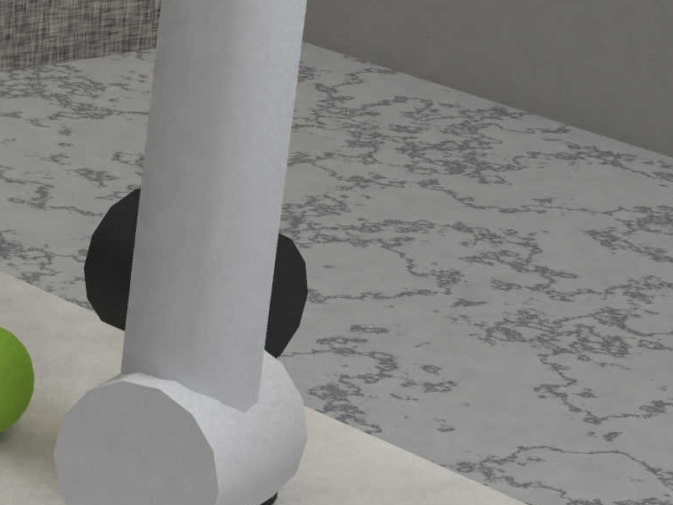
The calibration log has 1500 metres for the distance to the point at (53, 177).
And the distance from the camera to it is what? 1500 metres can't be right. It looks like about 6 metres.
